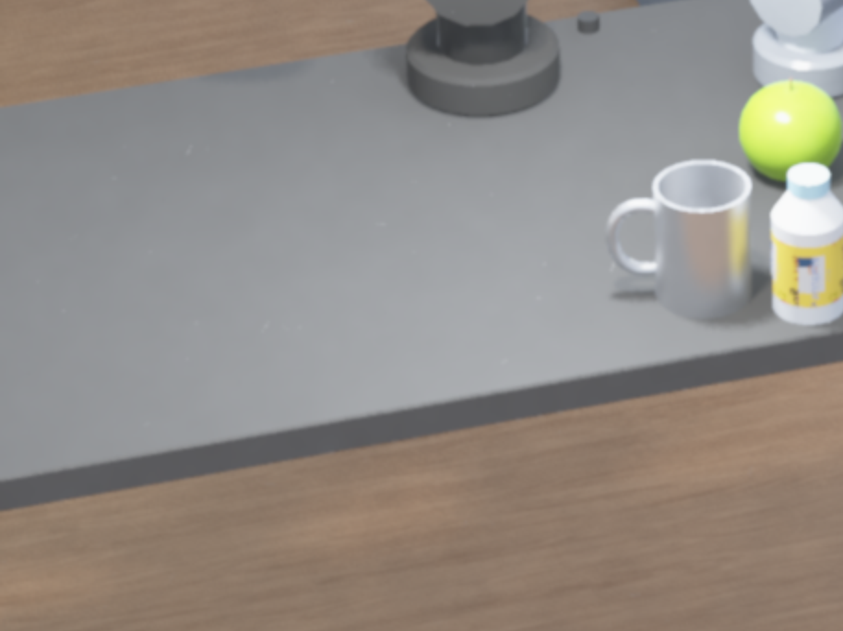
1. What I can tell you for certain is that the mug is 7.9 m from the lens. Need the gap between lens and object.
7.9 m
